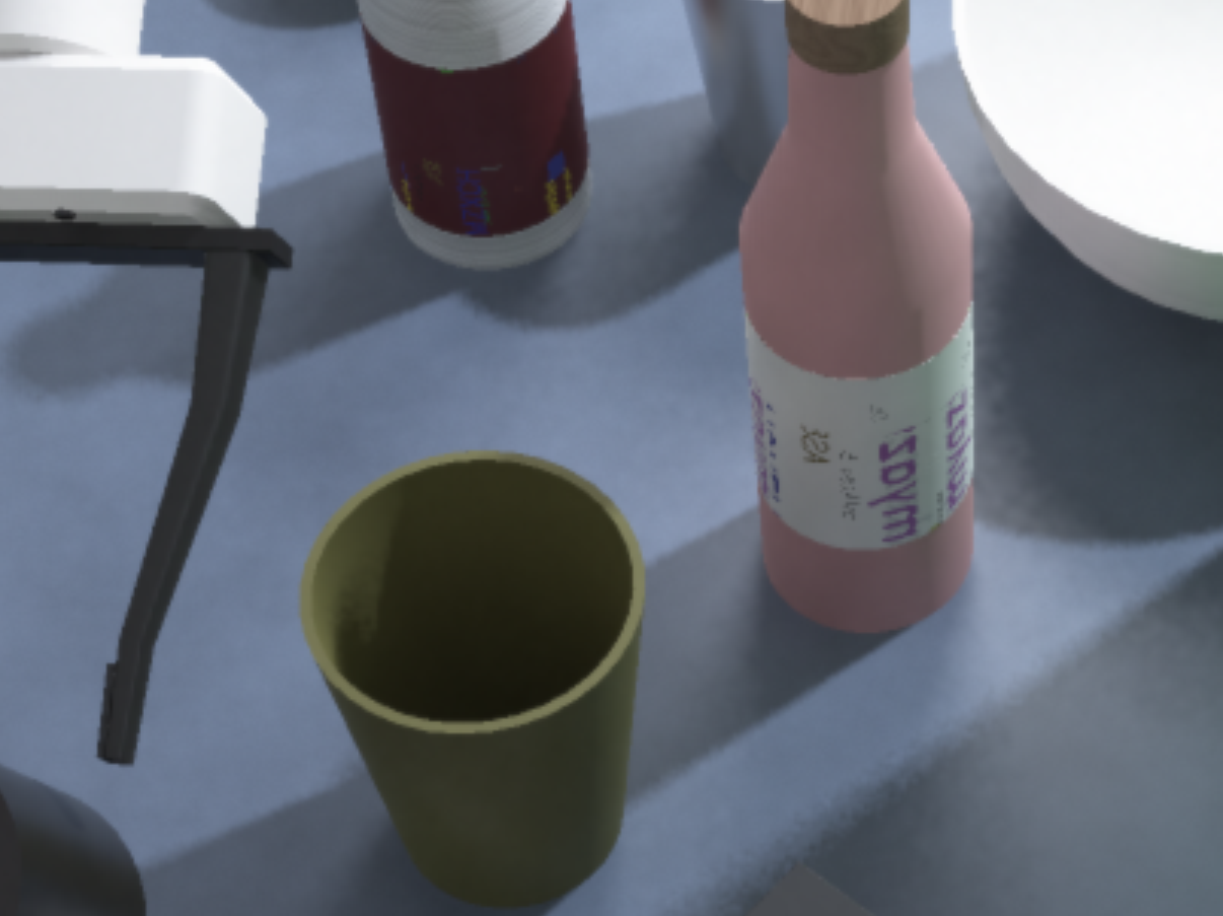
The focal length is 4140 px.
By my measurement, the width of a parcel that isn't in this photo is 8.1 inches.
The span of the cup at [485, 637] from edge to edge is 3.2 inches.
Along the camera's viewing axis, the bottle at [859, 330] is 41.3 inches out.
